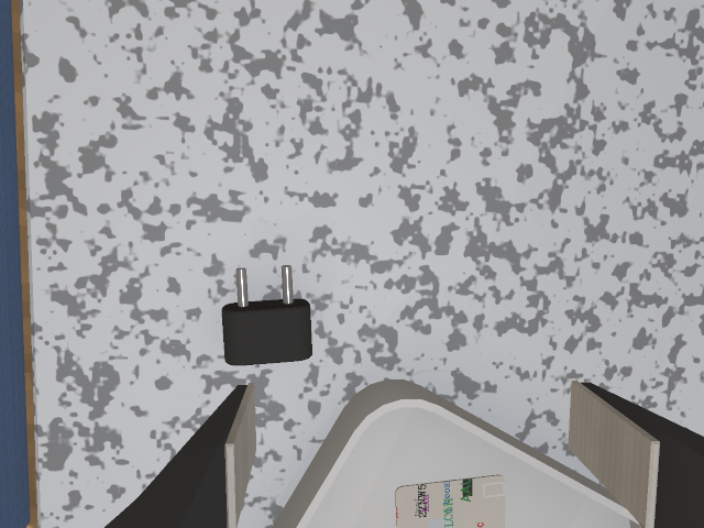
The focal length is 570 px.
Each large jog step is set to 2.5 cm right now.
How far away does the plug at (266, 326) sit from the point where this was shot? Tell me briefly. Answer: About 23 cm from the camera.
